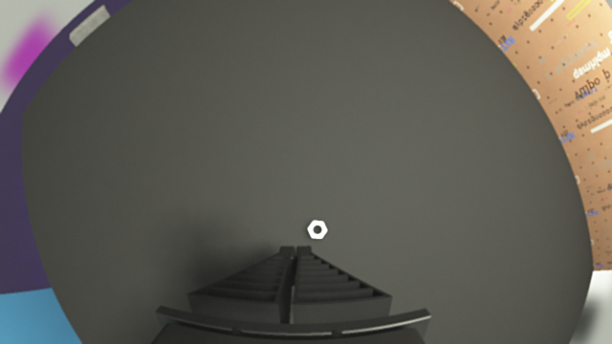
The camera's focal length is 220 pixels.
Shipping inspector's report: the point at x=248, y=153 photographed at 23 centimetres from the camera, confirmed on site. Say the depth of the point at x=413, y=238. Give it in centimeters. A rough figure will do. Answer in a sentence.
The point at x=413, y=238 sits 23 centimetres from the camera.
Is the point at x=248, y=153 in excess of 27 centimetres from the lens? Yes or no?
no
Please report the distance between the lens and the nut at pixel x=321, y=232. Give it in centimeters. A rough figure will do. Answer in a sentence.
Relative to the camera, the nut at pixel x=321, y=232 sits at a depth of 21 centimetres.
